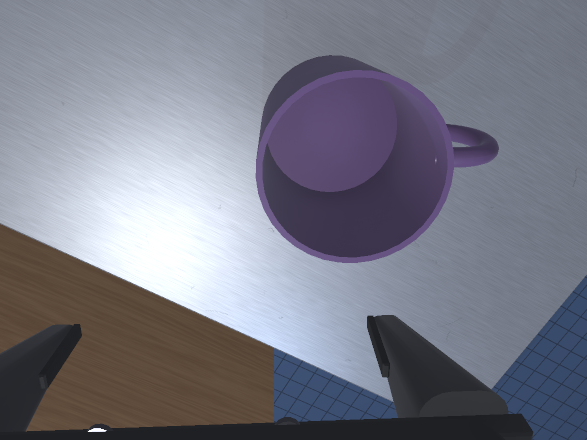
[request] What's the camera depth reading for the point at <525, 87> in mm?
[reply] Estimated at 327 millimeters.
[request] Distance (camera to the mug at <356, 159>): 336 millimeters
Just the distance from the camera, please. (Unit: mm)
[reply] It's 336 millimeters away.
